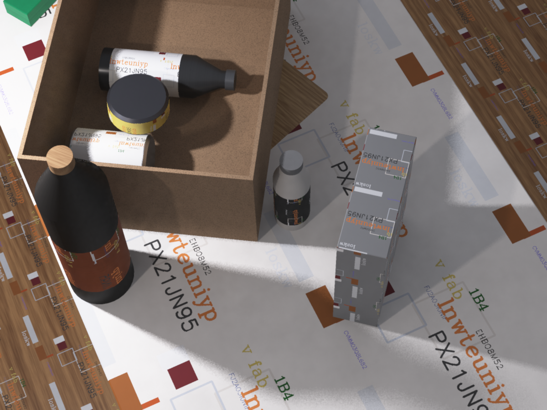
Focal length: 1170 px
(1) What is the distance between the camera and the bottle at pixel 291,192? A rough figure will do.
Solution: 151 cm
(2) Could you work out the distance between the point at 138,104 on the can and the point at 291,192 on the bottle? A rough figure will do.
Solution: 25 cm
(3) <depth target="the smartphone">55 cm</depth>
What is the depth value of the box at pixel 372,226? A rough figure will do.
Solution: 137 cm
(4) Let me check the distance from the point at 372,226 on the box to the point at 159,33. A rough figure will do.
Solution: 57 cm
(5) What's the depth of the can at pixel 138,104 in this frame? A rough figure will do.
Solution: 159 cm
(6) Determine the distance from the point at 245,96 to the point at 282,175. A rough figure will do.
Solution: 25 cm
